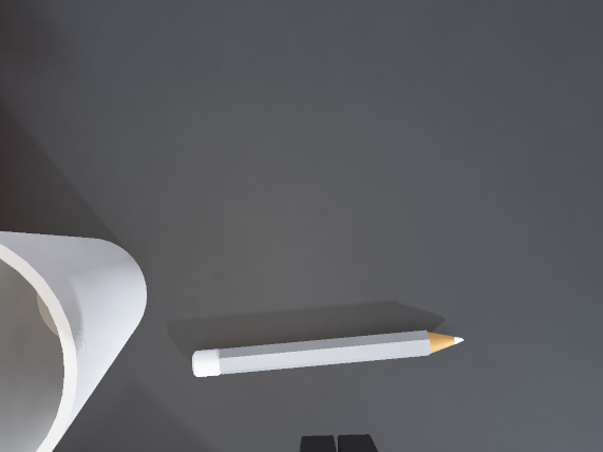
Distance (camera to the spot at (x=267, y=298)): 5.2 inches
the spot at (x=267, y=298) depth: 5.2 inches
